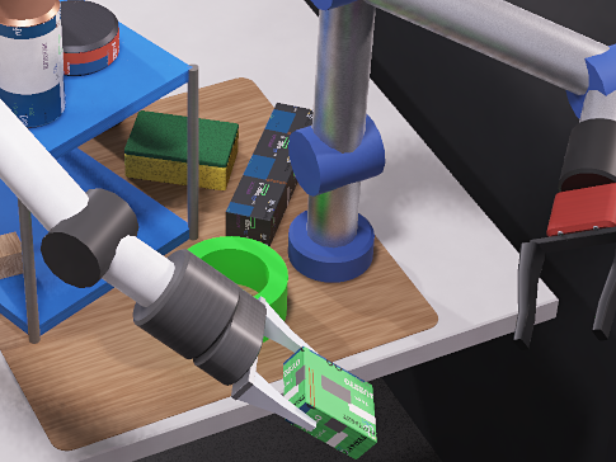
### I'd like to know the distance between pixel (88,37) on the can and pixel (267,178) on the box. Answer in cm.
28 cm.

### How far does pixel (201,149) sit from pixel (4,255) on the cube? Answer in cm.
26 cm.

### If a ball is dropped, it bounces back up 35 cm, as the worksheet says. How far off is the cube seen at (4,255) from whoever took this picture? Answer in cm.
193 cm.

